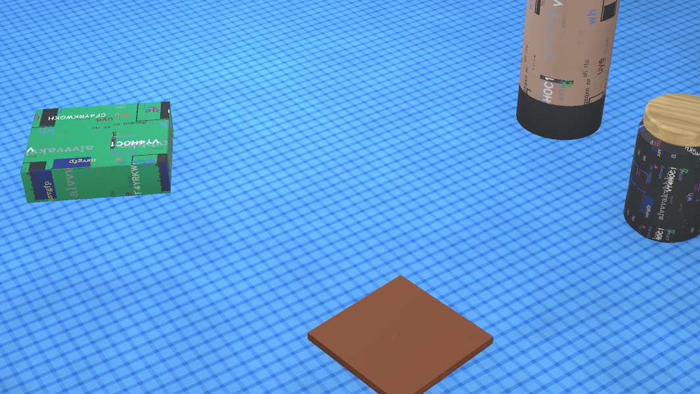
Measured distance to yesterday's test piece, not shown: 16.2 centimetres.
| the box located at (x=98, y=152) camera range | 98.8 centimetres |
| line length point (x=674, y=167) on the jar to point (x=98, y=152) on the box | 51.7 centimetres |
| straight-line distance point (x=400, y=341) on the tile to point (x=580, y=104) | 35.6 centimetres |
